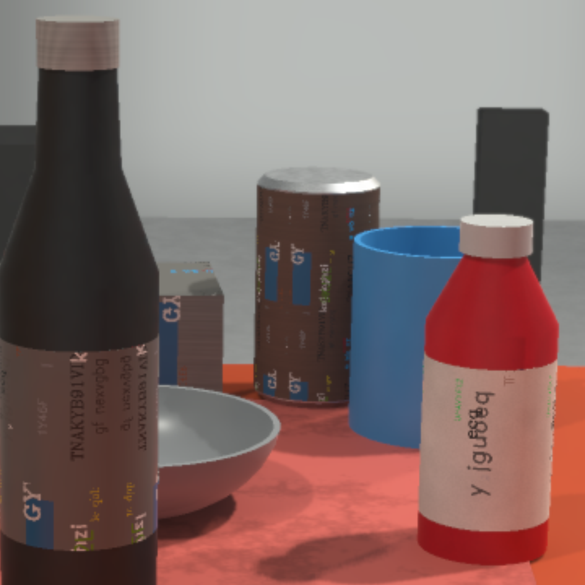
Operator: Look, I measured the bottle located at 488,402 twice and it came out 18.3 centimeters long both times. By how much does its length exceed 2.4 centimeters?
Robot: 15.9 centimeters.
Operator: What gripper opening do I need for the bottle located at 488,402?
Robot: 6.9 centimeters.
